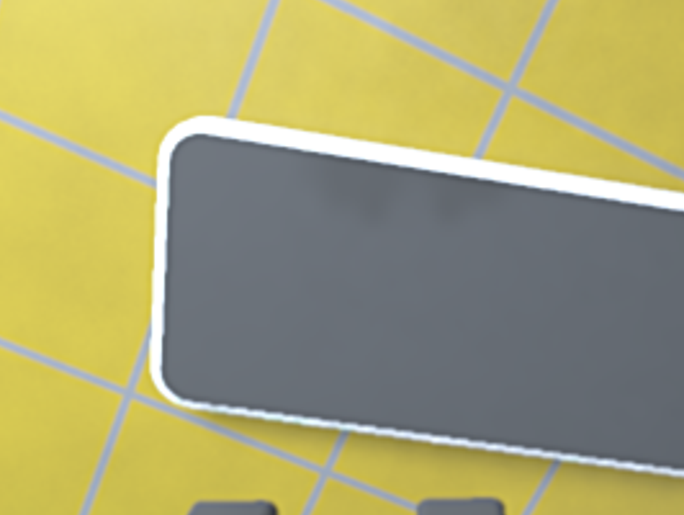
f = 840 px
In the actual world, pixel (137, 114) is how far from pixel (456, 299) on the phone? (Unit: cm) 8.5 cm
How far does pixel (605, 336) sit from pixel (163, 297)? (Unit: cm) 10.6 cm
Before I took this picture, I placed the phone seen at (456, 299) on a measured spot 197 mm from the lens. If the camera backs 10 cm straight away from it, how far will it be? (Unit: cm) 29.7 cm
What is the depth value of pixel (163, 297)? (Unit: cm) 20.5 cm
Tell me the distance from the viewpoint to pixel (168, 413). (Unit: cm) 22.3 cm
